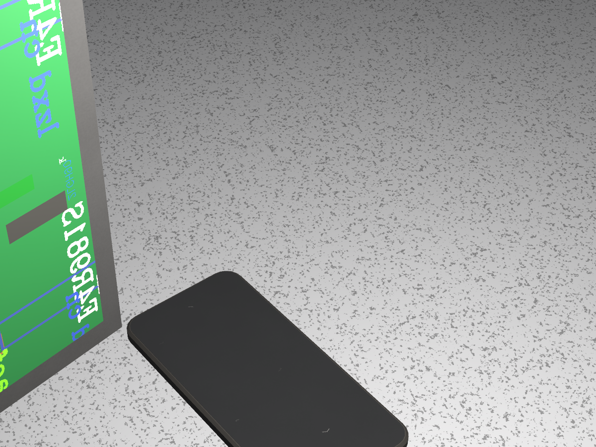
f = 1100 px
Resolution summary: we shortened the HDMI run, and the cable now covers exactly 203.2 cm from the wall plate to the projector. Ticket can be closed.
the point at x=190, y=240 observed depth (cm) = 66
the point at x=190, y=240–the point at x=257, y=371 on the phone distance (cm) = 11.7
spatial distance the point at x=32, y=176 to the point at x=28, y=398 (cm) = 23.2
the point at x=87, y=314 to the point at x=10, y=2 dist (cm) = 14.2
